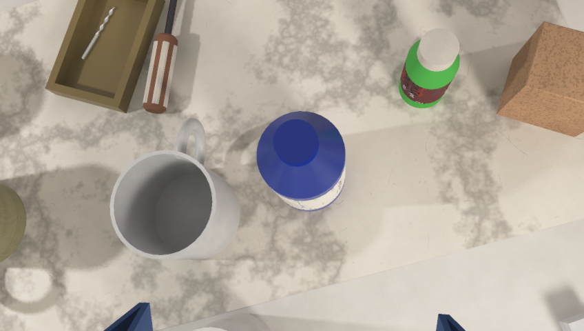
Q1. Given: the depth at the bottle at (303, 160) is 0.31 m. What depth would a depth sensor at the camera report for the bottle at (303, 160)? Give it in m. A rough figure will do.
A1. 0.31 m.

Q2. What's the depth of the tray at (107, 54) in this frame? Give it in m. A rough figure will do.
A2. 0.47 m.

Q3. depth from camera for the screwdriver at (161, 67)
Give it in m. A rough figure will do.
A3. 0.45 m.

